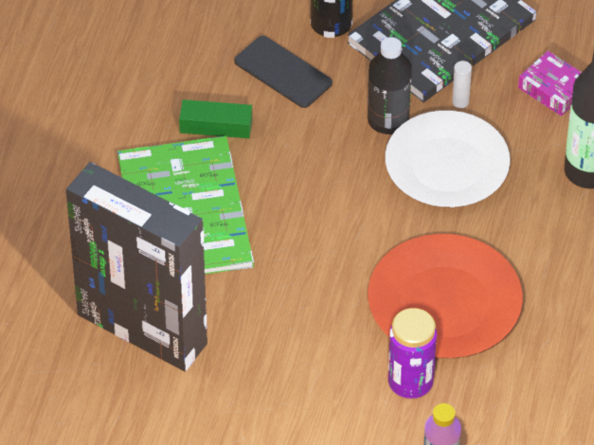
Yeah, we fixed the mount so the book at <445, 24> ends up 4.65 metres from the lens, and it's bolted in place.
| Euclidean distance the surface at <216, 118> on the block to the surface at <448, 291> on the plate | 0.46 metres. |
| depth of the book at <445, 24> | 4.65 metres. |
